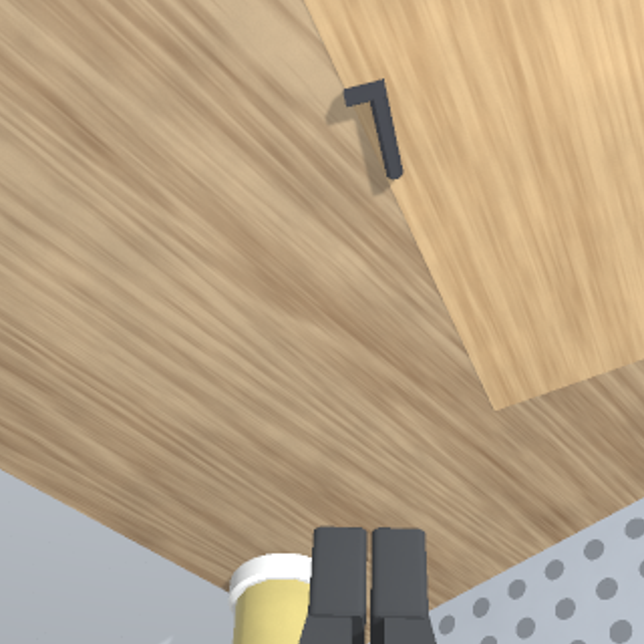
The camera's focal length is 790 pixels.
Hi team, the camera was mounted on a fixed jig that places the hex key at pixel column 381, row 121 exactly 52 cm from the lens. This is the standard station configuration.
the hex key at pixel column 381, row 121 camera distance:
52 cm.
